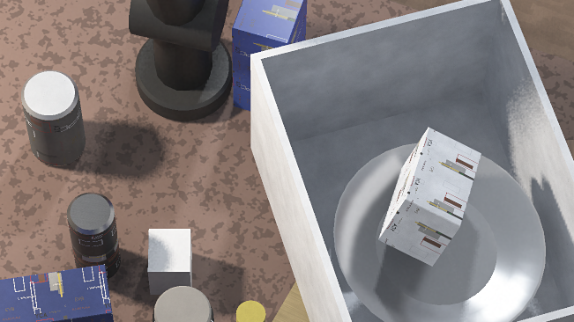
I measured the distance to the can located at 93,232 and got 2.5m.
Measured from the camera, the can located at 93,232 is 2.5m away.
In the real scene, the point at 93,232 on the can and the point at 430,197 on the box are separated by 0.39m, point to point.
